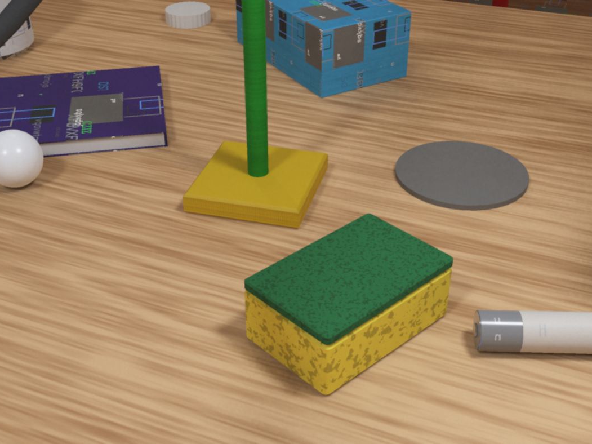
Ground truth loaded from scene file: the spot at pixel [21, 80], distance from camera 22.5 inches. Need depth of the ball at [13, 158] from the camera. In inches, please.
17.5
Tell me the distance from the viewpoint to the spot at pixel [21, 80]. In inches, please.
22.5
